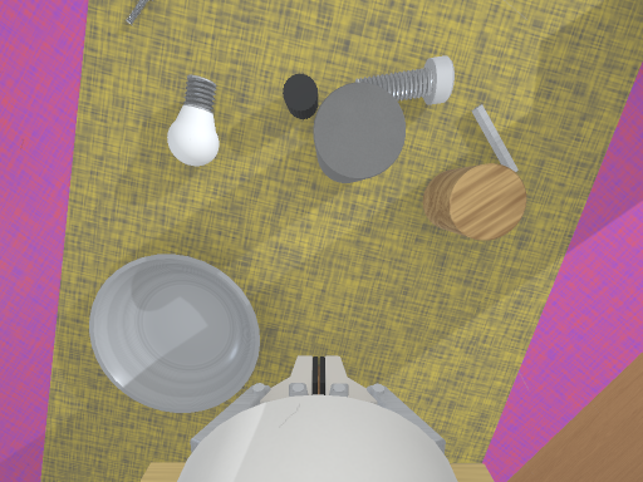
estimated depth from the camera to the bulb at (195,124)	168 mm
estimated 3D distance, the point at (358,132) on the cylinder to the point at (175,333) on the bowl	188 mm
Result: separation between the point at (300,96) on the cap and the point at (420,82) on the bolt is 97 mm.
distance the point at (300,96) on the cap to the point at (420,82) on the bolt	97 mm
